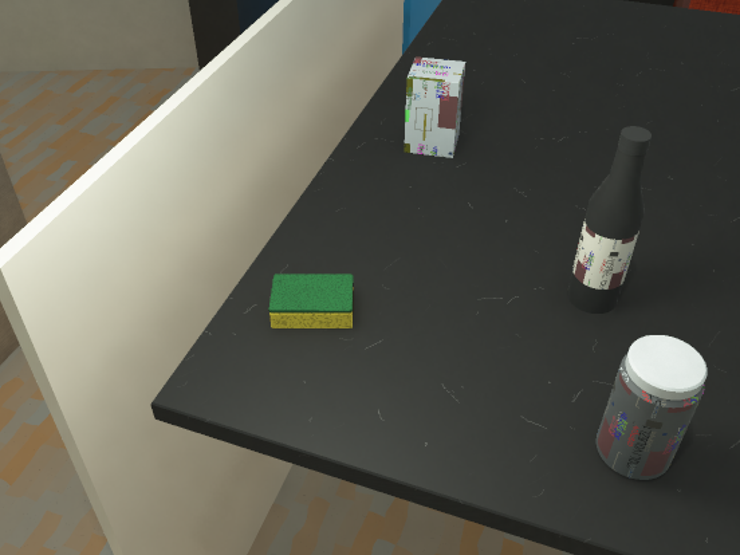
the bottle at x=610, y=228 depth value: 32.4 in
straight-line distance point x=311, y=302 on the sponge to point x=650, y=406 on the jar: 15.2 in
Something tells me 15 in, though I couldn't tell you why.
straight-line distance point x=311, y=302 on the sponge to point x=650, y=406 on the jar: 15.2 in
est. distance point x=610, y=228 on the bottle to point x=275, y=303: 15.1 in
